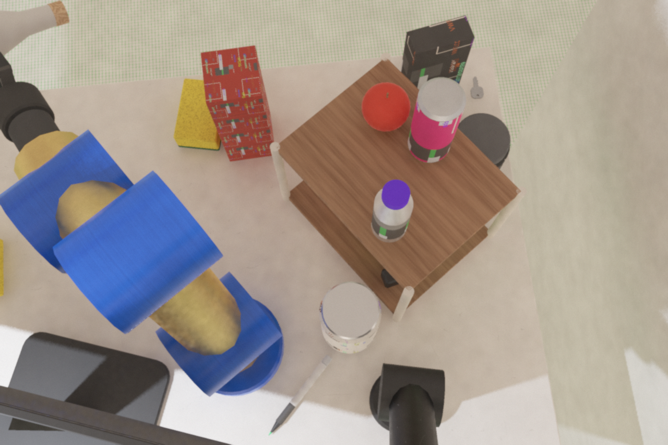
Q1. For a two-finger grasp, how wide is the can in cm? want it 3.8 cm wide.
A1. 5.1

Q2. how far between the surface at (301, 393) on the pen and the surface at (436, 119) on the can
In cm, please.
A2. 45.3

